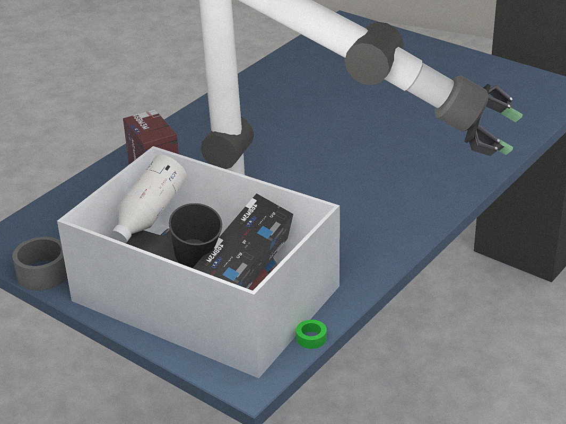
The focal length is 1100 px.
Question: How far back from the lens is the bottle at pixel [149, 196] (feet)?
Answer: 5.9 feet

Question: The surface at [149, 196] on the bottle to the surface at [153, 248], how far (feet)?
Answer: 0.3 feet

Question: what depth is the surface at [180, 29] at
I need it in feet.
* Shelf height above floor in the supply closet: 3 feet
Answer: 14.9 feet

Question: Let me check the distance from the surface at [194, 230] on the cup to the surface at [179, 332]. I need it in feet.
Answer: 0.5 feet

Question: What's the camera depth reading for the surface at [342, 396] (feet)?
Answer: 9.2 feet

